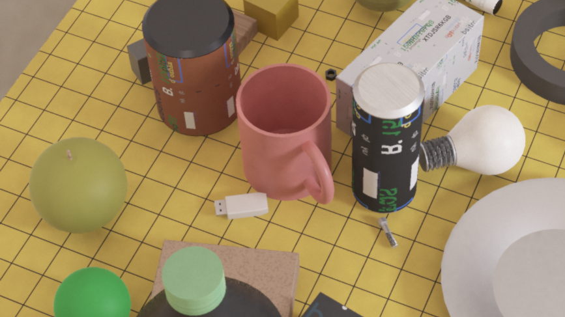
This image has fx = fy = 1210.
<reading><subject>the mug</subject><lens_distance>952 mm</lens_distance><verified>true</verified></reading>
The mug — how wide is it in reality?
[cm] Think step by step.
Distance from the camera = 95.2 cm (from the question)
Opposite edges: (239, 135), (331, 132)
Apparent size = √((331 - 239)² + (135 - 132)²) = 92 px
Real size = distance from the camera × apparent size / focal length = 95.2 × 92 / 1210 = 7.2 cm
